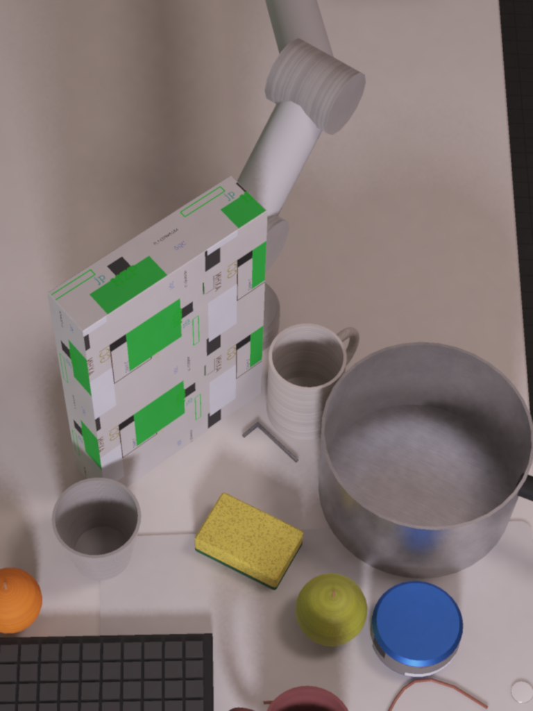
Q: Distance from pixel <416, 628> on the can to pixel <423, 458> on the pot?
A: Approximately 0.2 metres.
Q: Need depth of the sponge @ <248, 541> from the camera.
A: 1.58 metres.
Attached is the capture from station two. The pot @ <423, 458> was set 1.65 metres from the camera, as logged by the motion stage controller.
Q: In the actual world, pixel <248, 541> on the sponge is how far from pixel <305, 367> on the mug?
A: It comes to 0.21 metres.
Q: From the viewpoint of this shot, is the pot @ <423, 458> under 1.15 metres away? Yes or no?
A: No.
